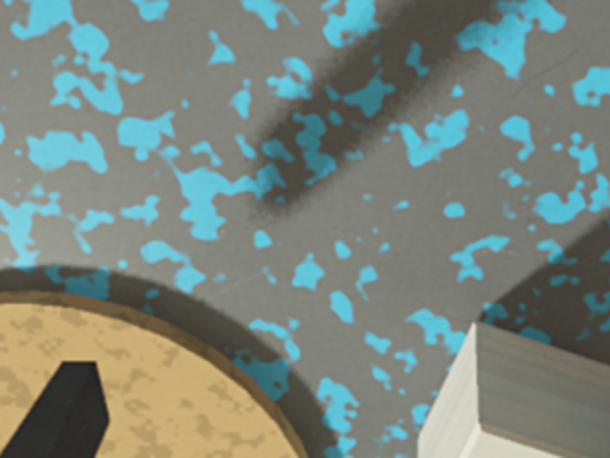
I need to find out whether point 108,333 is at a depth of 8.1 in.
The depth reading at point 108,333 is 6.3 in.
